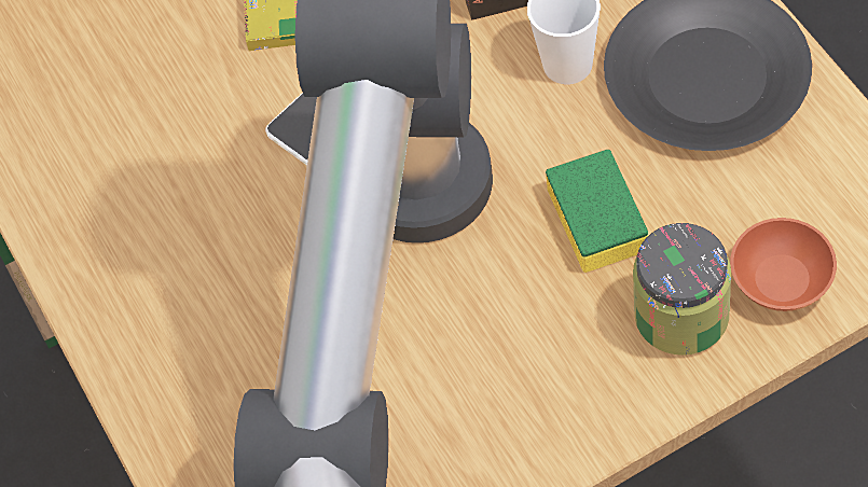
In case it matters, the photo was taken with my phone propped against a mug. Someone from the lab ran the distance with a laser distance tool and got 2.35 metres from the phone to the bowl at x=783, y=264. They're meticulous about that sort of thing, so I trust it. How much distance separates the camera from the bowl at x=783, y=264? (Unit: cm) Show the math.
Depth ≈ 235.0 cm, as given
So the depth is 235.0 cm.
